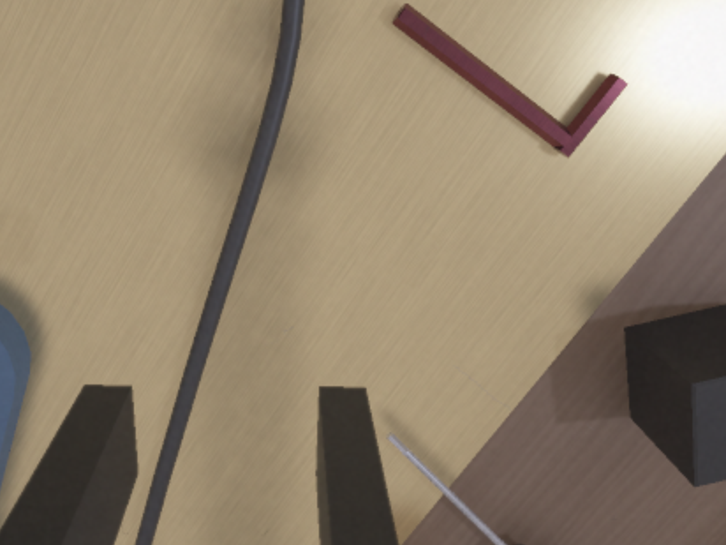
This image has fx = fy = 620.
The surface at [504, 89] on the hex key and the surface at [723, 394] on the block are 12.2 cm apart.
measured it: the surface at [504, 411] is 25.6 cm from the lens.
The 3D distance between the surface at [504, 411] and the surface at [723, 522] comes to 12.4 cm.
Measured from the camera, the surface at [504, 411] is 25.6 cm away.
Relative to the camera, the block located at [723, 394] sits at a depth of 21.6 cm.
